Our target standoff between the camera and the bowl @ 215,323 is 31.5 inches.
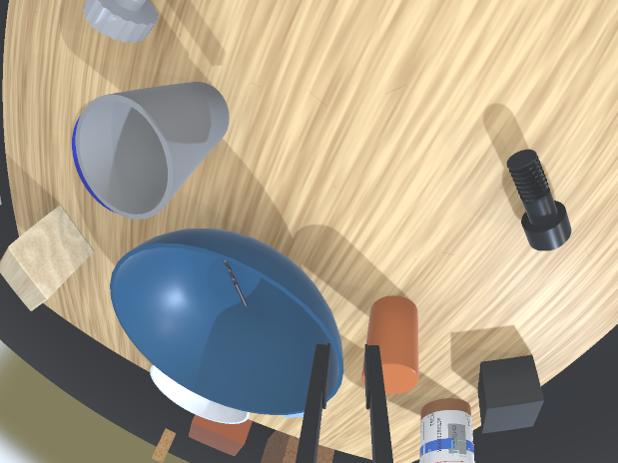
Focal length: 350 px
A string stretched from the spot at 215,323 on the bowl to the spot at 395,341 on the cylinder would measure 6.8 inches.
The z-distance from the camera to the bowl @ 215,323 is 12.2 inches.
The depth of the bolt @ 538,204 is 6.6 inches.
